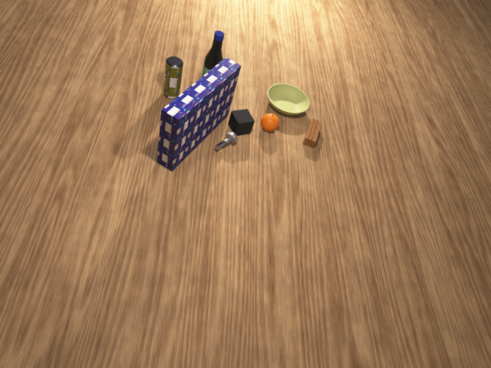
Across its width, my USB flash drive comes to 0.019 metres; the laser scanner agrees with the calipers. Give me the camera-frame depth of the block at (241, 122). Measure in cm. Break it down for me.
True span ≈ 8.7 cm
Edges: (228, 124), (254, 120)
Span in the image = √((254 - 228)² + (124 - 120)²) = 26 px
Focal length ≈ 390 px
Depth = focal length × true span / span in the image = 390 × 8.7 / 26 = 130.5 cm
